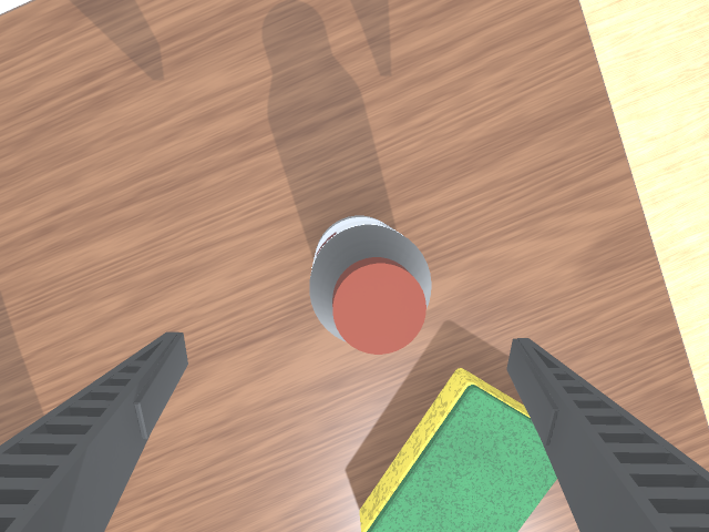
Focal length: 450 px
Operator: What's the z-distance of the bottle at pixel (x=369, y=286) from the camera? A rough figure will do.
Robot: It's 14 cm away.
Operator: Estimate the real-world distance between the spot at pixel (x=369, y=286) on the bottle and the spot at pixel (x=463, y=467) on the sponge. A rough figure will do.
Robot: Roughly 15 cm in a straight line.
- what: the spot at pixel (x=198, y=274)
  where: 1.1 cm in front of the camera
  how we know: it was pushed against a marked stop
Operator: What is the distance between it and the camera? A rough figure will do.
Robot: Roughly 24 cm. The 1.1 cm figure must have the wrong number or unit.
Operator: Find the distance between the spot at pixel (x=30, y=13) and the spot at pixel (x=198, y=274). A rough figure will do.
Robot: Somewhere around 15 cm.
